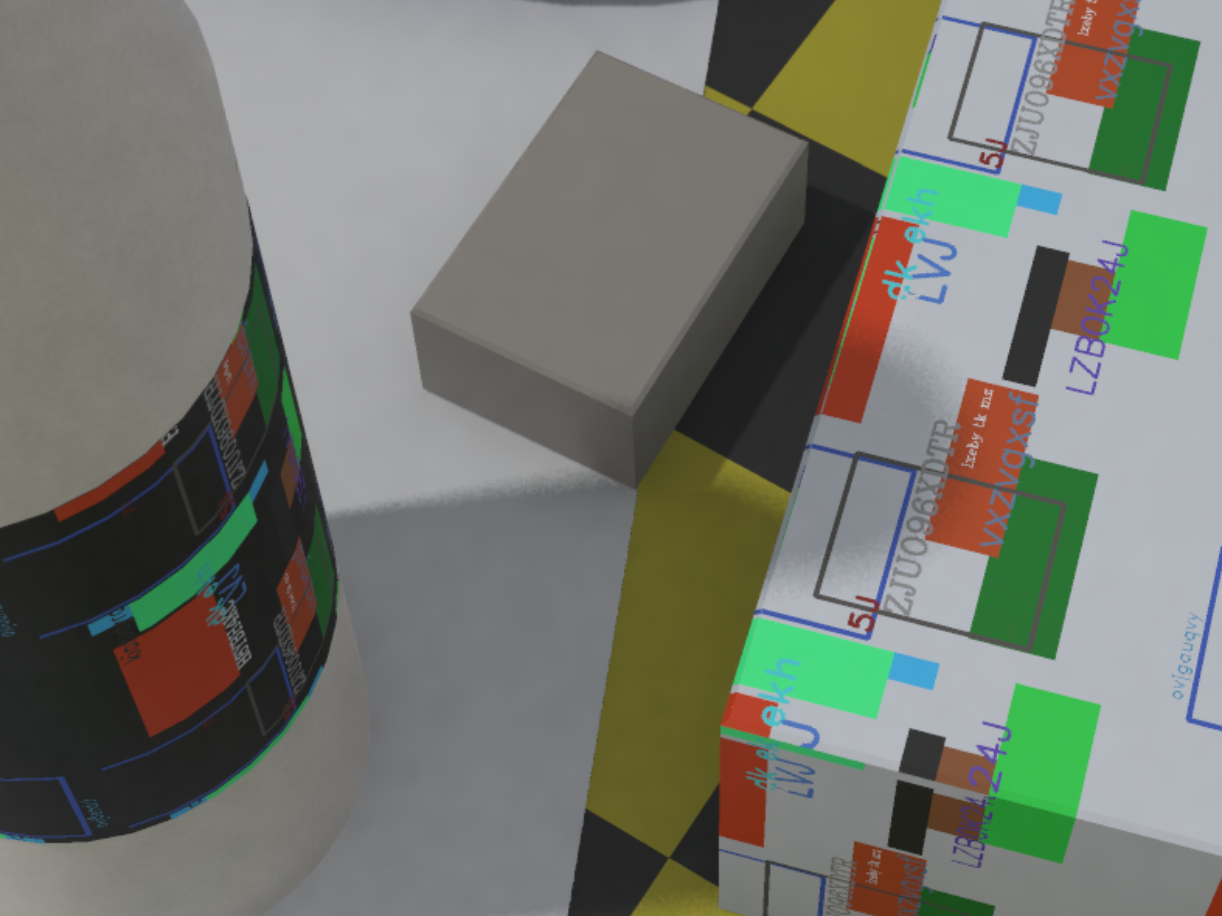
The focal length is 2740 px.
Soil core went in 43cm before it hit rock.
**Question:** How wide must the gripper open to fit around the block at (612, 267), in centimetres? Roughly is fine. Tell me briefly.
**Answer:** About 4cm.

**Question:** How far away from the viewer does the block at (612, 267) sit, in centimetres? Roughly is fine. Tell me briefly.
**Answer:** About 38cm.

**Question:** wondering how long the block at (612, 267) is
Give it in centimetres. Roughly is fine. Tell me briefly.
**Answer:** That's around 6cm.

